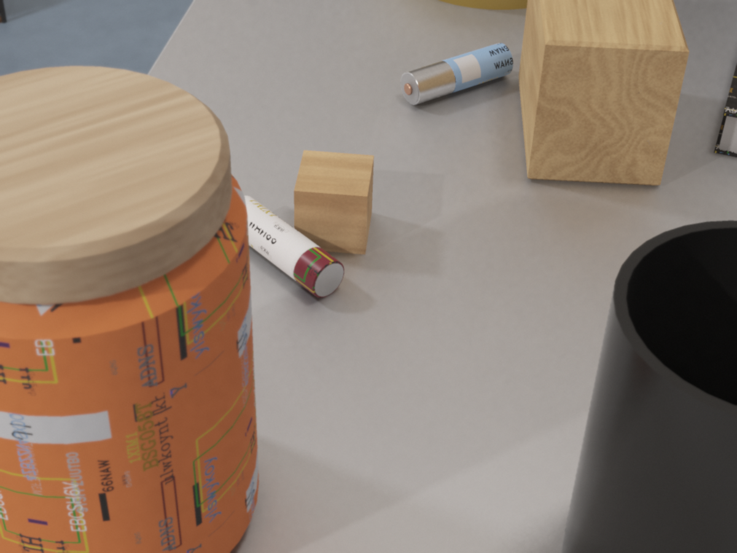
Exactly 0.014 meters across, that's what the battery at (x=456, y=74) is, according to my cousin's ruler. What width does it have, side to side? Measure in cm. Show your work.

Actual size ≈ 1.4 cm (your figure)
There's nothing to calculate: the width is 1.4 cm.
